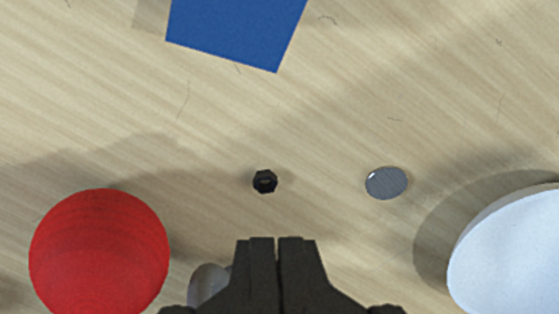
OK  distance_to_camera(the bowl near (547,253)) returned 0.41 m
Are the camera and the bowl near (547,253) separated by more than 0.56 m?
no

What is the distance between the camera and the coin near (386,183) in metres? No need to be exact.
approx. 0.37 m

